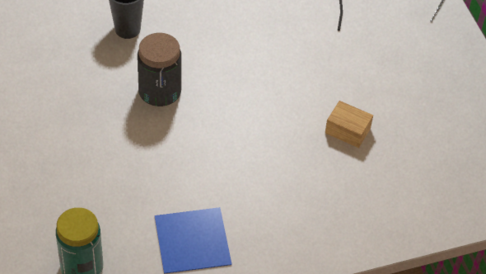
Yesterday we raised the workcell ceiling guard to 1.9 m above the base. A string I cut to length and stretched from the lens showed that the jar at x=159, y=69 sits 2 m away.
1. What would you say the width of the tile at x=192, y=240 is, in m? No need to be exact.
0.1
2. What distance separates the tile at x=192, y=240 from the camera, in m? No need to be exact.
1.9
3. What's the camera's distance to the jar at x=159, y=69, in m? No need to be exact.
2
